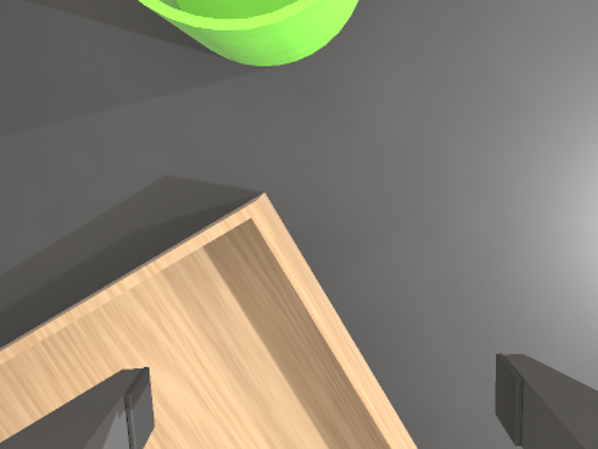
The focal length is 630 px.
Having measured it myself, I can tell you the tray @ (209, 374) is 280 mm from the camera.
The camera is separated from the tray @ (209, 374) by 280 mm.
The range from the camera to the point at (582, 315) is 271 mm.
